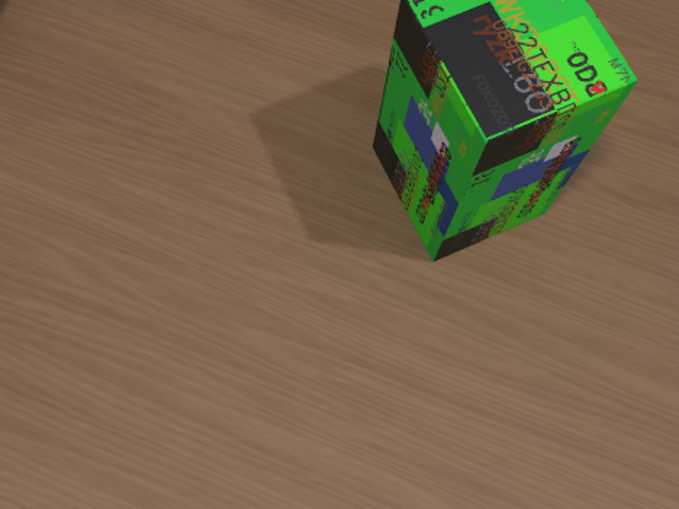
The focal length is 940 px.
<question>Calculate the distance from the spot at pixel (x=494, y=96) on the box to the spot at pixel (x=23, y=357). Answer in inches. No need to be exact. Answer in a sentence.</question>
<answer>That's roughly 10 in.</answer>
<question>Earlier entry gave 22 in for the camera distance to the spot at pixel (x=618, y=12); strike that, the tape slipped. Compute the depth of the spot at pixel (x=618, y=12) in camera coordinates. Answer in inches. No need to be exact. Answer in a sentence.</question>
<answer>The camera is 21 in from the spot at pixel (x=618, y=12).</answer>
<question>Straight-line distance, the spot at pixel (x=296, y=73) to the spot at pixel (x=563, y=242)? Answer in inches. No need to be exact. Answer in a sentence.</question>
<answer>It comes to 7 in.</answer>
